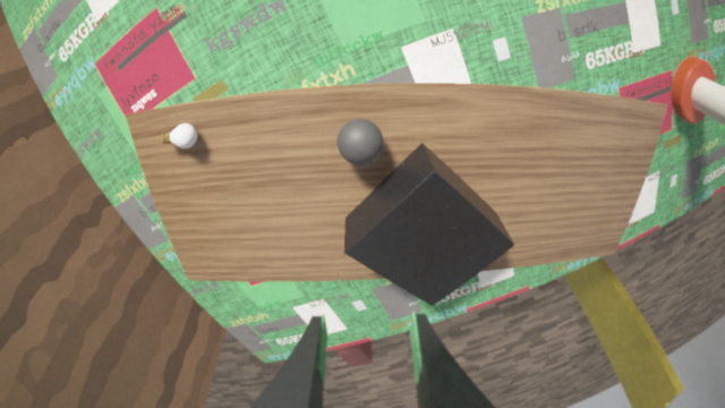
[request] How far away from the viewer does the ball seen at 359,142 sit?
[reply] It's about 28.3 centimeters away.
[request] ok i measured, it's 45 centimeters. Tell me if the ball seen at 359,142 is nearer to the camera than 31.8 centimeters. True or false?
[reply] False
